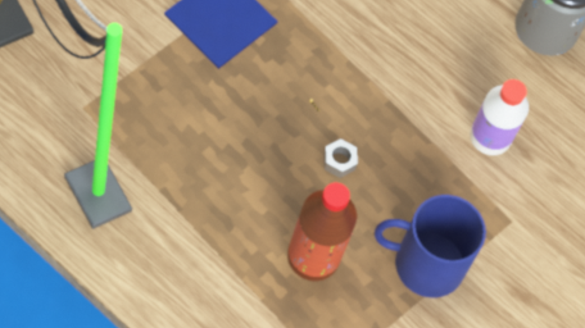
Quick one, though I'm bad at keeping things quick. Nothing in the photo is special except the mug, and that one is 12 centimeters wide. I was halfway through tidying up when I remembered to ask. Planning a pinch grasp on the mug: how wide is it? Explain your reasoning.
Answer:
Actual span = 12.0 cm (given)
There's nothing to calculate: the width is 12.0 cm.
